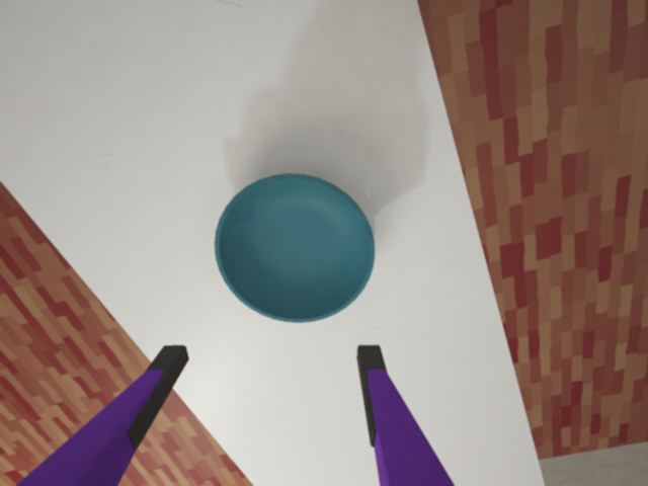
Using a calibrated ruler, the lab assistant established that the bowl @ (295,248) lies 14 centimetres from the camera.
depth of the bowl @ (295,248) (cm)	14
